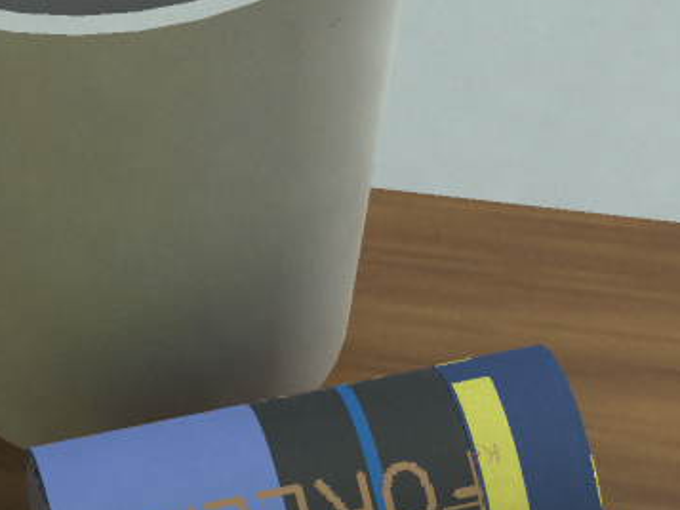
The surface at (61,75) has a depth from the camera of 0.442 meters.
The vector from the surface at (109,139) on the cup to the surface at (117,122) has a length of 0.003 meters.
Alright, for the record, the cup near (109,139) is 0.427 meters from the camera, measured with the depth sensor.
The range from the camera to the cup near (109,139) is 0.427 meters.
